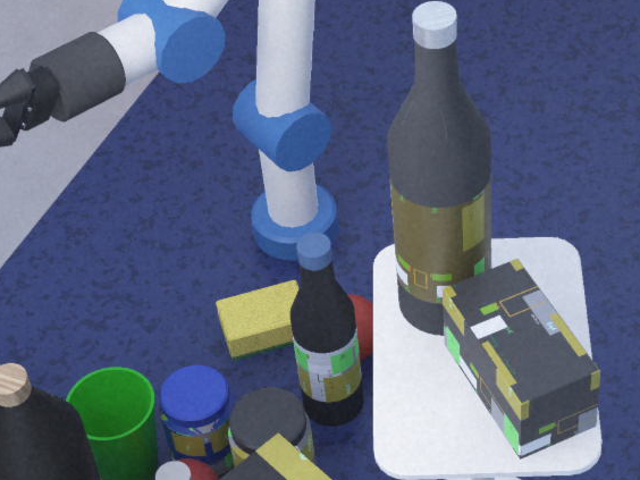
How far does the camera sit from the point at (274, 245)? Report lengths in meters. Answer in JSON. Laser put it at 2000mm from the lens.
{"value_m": 2}
